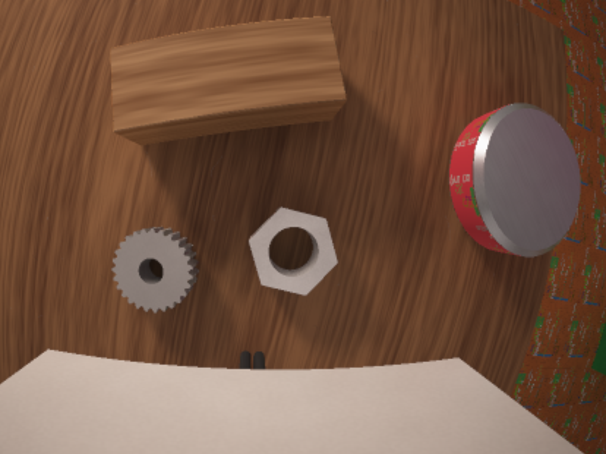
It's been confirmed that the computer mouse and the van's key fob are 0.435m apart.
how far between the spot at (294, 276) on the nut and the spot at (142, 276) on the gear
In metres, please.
Approx. 0.077m.
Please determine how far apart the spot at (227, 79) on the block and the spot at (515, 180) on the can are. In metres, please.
Approx. 0.153m.
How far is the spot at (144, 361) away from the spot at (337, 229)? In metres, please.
Approx. 0.134m.
